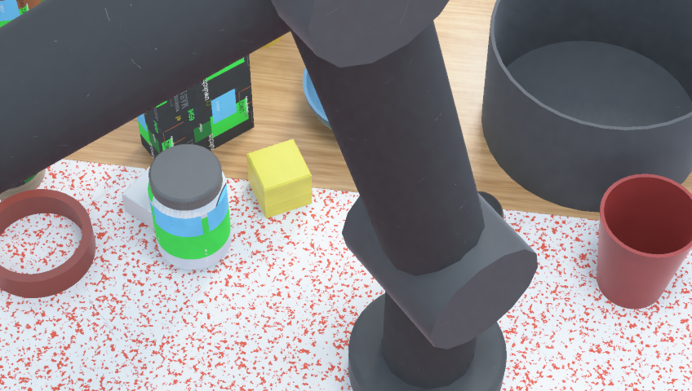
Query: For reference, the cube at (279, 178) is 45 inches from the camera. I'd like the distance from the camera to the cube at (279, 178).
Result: In camera coordinates, the cube at (279, 178) has a depth of 45 inches.
